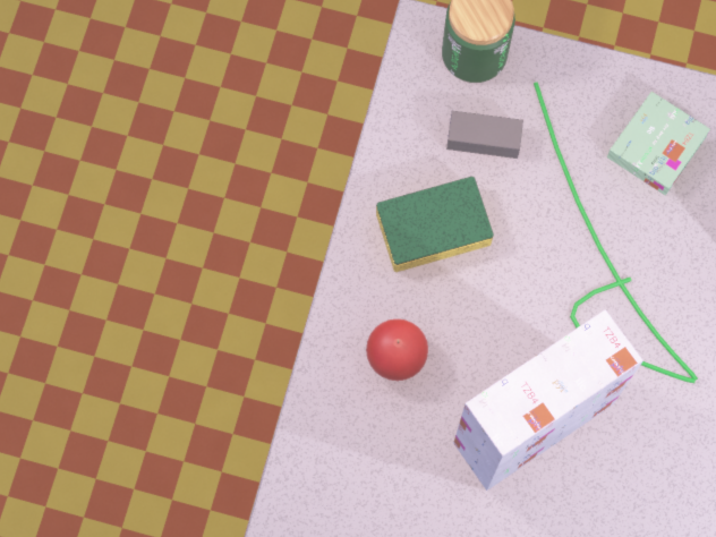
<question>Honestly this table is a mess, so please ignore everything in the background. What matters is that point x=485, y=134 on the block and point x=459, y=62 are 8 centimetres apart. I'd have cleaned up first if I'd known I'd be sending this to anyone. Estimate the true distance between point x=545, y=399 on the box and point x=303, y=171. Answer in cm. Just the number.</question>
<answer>101</answer>
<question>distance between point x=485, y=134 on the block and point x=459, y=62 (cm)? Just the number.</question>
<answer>8</answer>
